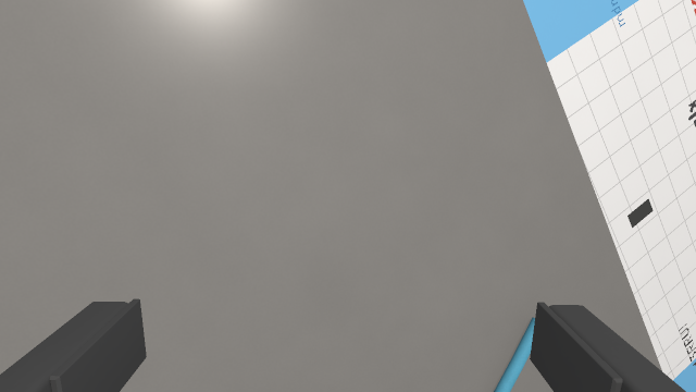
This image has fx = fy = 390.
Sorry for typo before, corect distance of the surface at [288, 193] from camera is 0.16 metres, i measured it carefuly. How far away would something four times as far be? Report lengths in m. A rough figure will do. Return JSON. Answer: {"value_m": 0.64}
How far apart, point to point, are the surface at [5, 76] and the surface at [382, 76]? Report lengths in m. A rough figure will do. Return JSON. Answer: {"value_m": 0.13}
